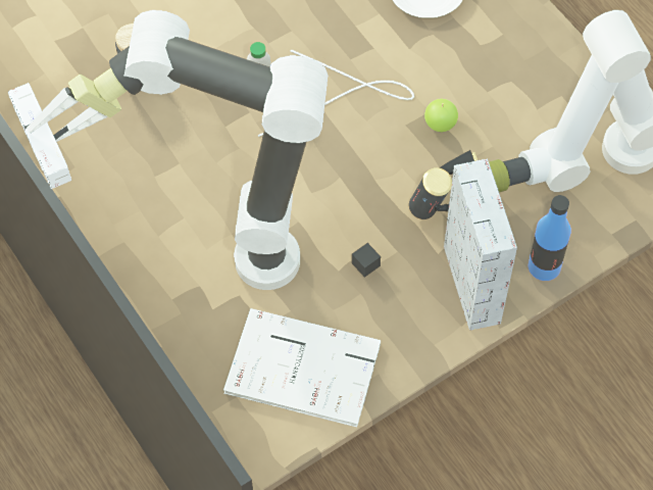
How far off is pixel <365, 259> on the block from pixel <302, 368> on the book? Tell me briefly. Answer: It comes to 0.8 feet.
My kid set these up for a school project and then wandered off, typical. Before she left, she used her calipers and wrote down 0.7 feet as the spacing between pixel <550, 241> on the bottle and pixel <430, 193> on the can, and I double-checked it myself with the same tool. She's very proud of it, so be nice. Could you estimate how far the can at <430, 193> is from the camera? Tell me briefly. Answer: The camera is 8.3 feet from the can at <430, 193>.
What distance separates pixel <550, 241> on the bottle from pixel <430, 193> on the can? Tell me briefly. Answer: 0.7 feet, going by the figure you gave.
